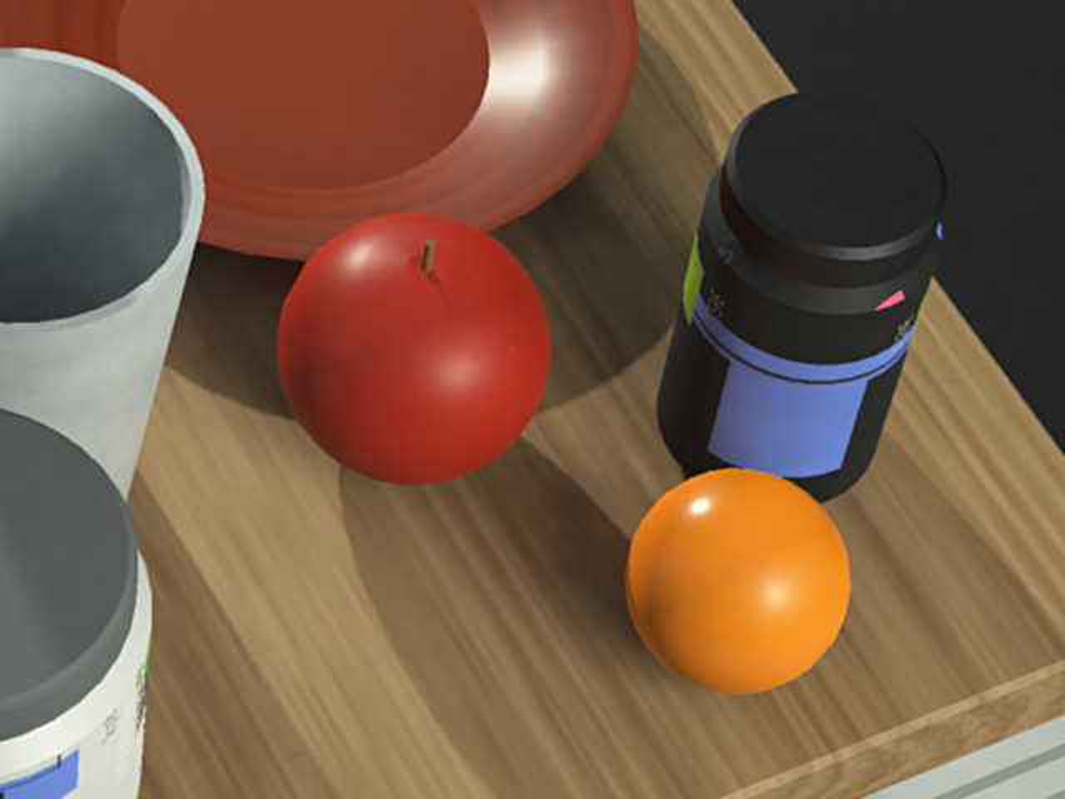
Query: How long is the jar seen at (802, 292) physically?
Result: 10.3 cm
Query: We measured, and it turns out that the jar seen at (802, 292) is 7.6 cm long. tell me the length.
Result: 7.6 cm
